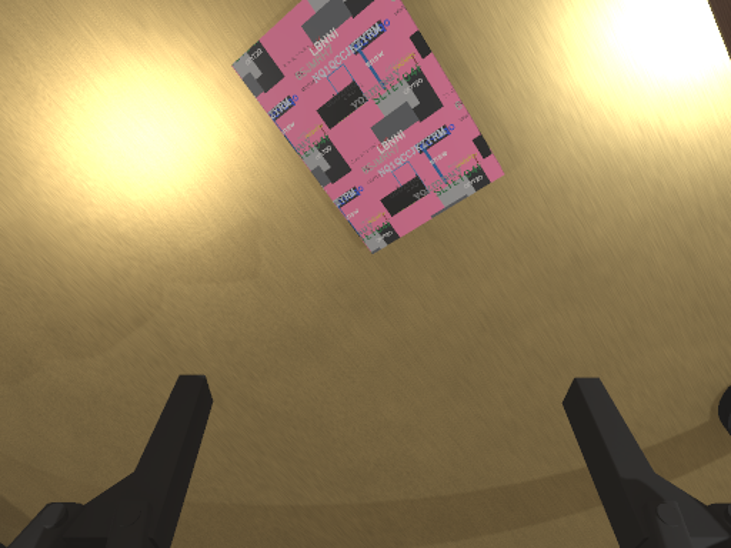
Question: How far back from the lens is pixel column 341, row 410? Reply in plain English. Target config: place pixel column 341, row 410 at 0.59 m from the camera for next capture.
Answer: Looks like 0.488 m.

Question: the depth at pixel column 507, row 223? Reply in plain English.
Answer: It's 0.373 m away.

